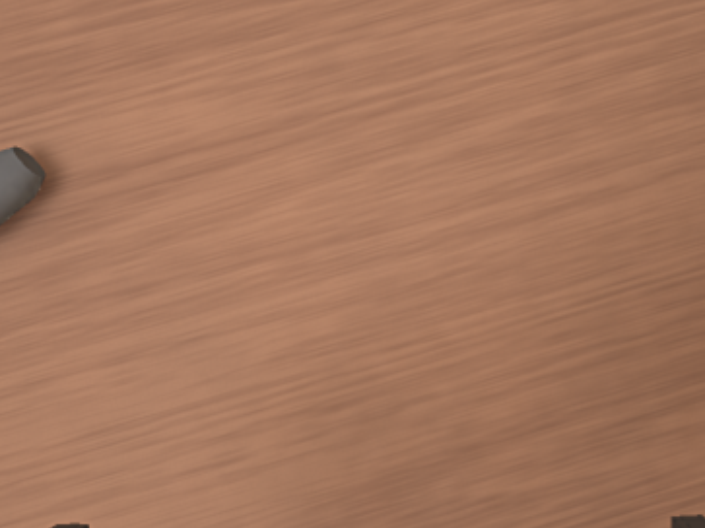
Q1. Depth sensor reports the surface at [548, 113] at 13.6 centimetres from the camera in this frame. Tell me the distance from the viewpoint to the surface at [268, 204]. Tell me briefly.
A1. The camera is 14.4 centimetres from the surface at [268, 204].

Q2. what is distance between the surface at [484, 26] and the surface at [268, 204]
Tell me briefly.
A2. It comes to 6.1 centimetres.

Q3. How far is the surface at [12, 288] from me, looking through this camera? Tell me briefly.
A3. Depth: 15.1 centimetres.

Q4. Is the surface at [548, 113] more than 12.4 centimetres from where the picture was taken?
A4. Yes.

